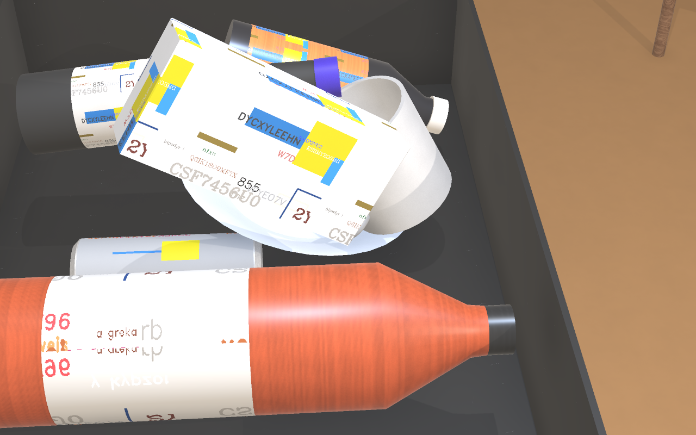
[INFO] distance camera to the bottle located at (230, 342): 60.5 centimeters
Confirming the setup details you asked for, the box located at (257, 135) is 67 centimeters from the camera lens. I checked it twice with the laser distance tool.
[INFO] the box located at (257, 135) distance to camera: 67 centimeters
